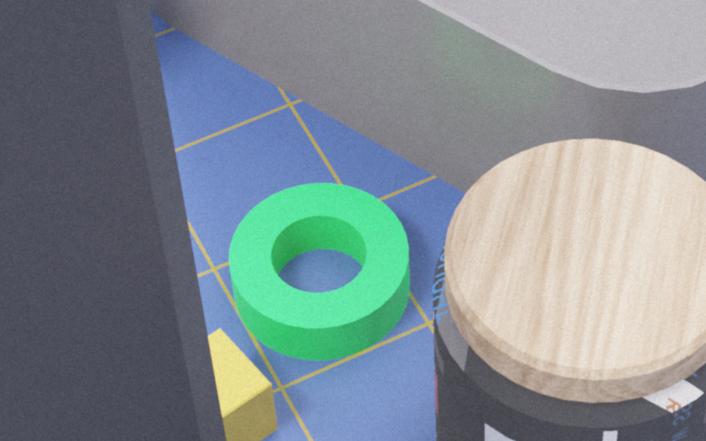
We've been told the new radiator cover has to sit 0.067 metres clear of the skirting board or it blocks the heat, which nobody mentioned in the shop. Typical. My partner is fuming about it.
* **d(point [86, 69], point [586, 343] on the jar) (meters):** 0.17
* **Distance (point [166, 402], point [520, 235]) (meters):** 0.11
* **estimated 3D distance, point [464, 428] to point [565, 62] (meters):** 0.22
